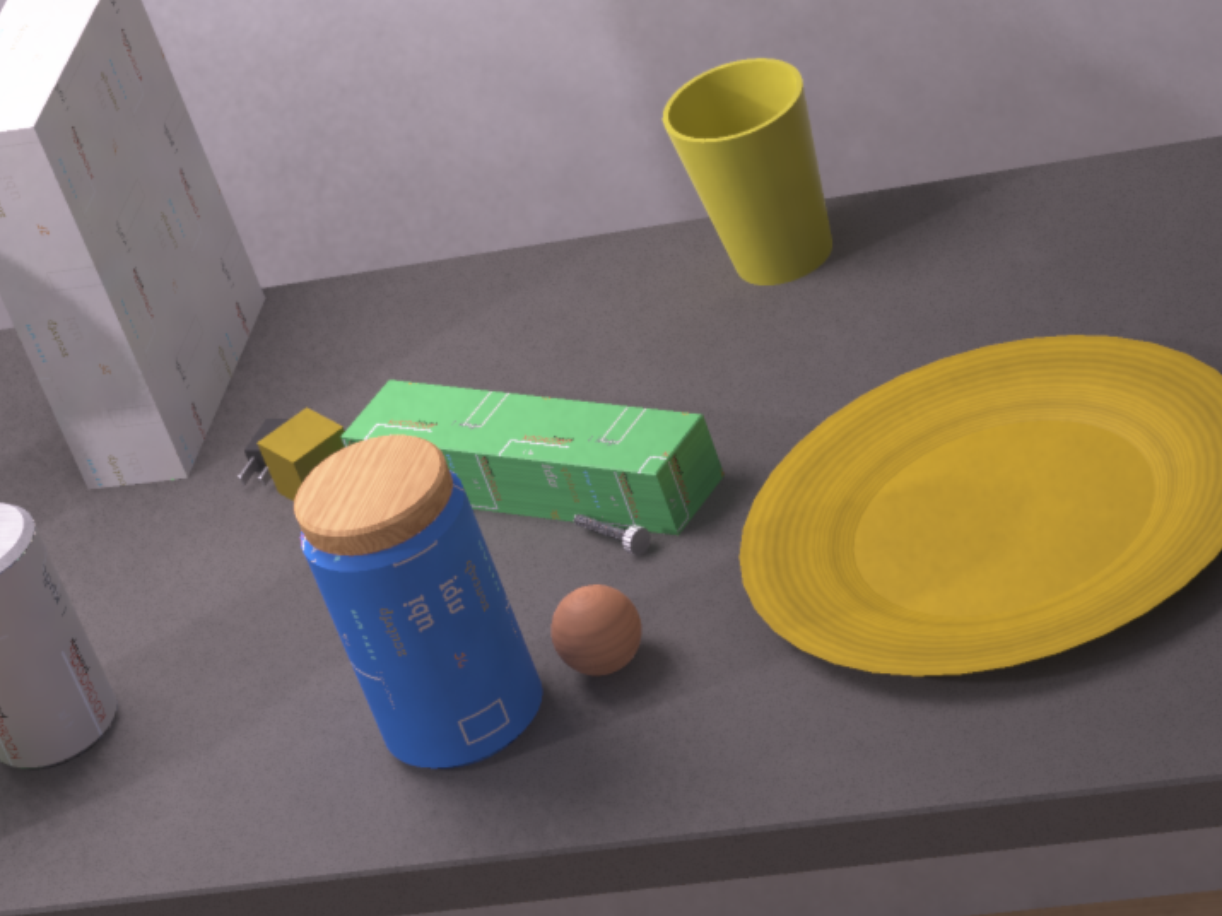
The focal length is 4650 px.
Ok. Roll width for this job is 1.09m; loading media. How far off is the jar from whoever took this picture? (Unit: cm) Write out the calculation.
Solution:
Real span ≈ 15.9 cm
Edges: (353, 444), (479, 760)
Span in pixels = sqrt((479 - 353)^2 + (760 - 444)^2) = 340 px
Depth = focal length * real span / span in pixels = 4650 * 15.9 / 340 = 217.5 cm
